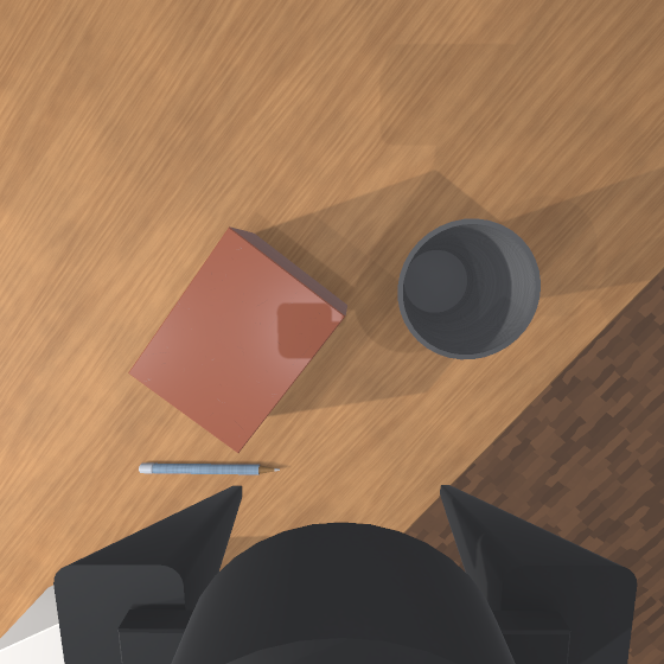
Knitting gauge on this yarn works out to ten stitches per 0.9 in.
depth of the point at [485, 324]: 11.1 in.
